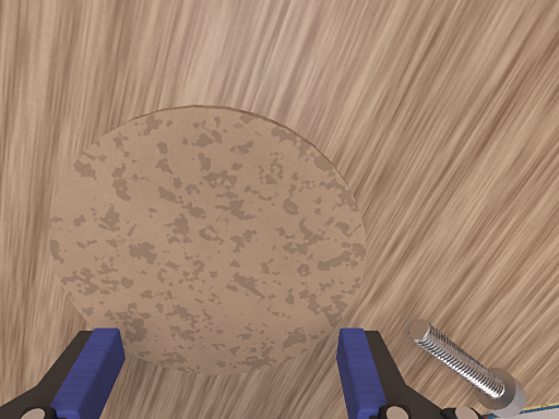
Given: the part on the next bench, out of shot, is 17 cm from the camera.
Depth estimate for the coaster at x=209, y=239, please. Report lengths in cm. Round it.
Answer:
11 cm.
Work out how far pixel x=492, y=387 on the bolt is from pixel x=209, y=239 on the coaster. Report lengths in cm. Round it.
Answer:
11 cm.
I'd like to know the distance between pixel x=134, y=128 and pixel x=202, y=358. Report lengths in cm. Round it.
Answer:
8 cm.
